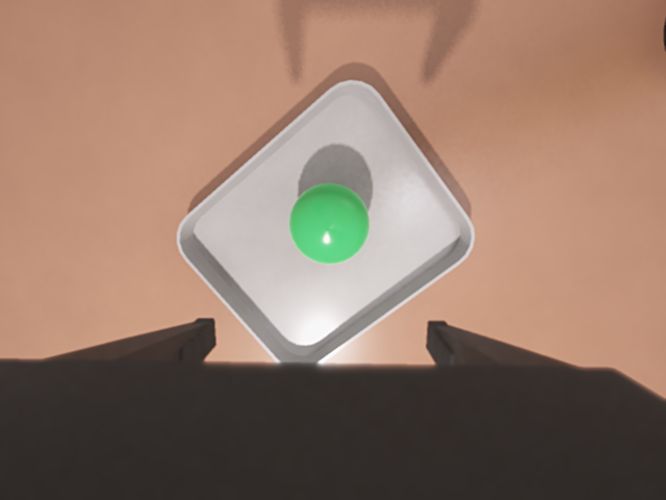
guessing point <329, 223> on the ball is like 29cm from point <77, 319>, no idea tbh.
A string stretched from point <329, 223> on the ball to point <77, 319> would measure 30cm.
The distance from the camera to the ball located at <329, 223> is 20cm.
